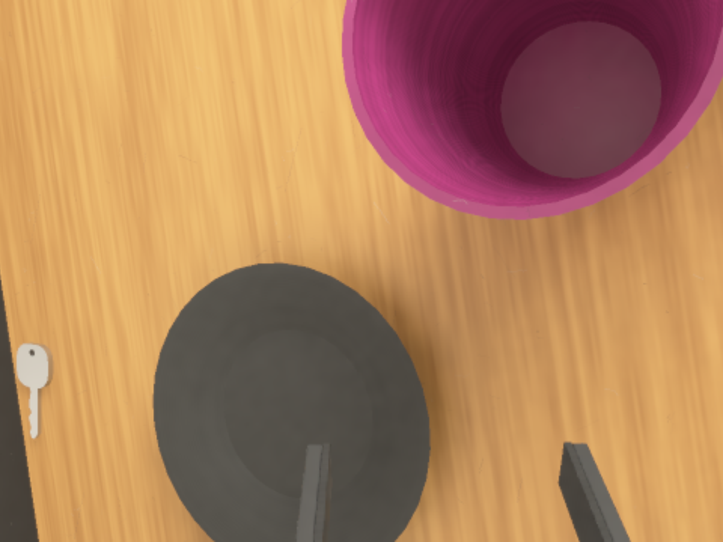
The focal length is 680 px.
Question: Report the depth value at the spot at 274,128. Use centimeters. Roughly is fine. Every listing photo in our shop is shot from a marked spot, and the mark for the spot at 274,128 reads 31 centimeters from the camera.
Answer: 31 centimeters.

